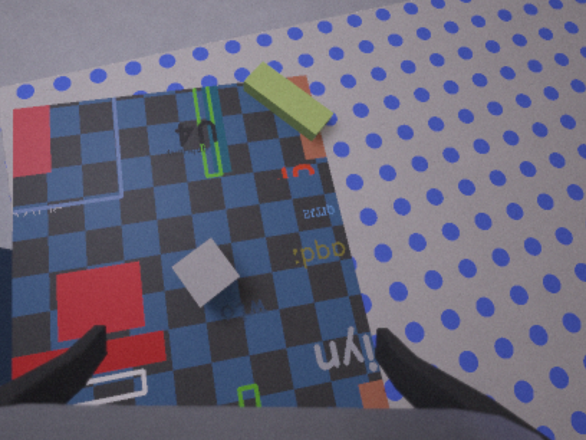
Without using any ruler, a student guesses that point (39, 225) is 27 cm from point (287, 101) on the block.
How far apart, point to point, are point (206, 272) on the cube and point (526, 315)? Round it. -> 29 cm
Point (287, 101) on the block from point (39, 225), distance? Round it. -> 25 cm
